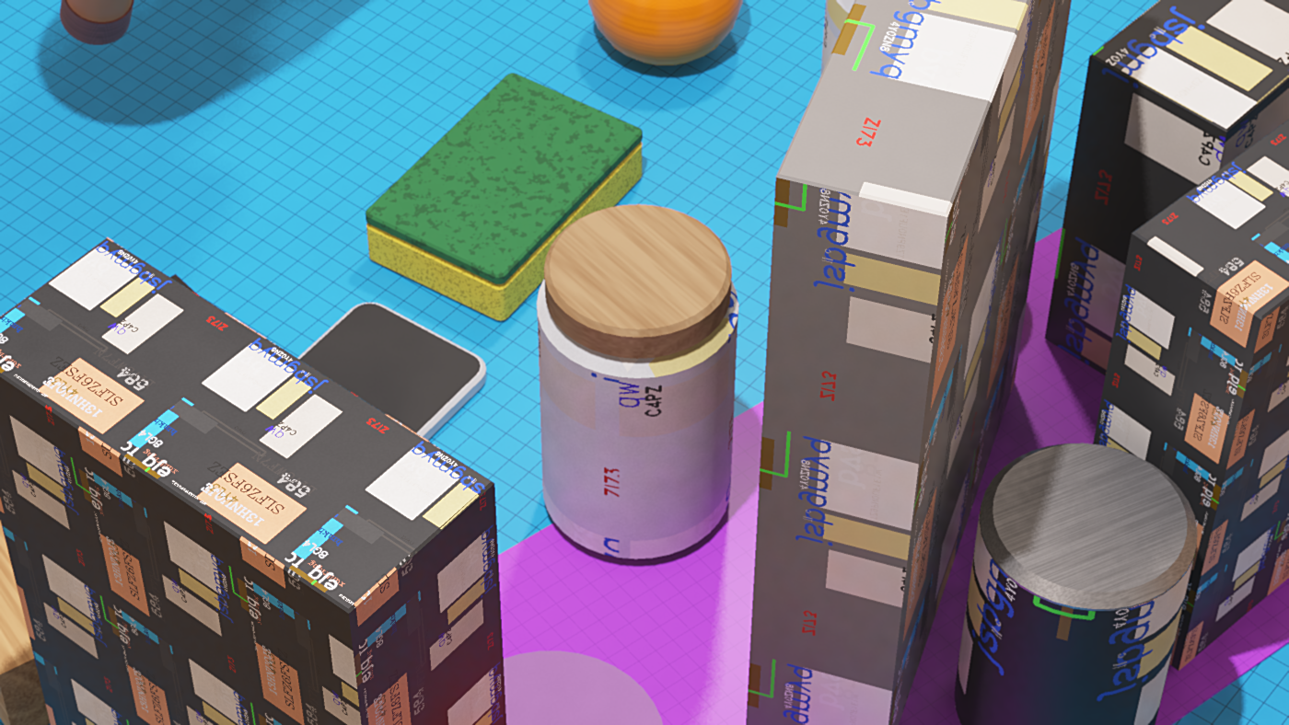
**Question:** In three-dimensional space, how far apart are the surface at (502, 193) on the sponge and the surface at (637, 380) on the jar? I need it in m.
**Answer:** About 0.206 m, straight-line.

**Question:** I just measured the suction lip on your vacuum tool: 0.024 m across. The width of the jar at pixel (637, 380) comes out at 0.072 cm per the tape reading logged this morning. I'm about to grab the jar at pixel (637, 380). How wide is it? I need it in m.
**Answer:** It looks closer to 0.072 m, so I'd double-check that 0.072 cm.

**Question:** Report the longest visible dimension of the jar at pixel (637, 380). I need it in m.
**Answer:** About 0.139 m.

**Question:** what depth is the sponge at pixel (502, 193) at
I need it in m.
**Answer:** 1.196 m from the camera.

